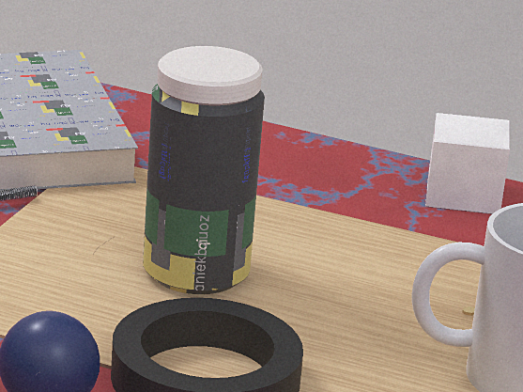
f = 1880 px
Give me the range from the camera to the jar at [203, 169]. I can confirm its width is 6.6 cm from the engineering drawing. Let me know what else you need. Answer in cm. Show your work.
Physical span ≈ 6.6 cm (your figure)
Edges: (148, 165), (257, 174)
Span in the image = √((257 - 148)² + (174 - 165)²) = 109 px
Depth = focal length × physical span / span in the image = 1880 × 6.6 / 109 = 113.8 cm
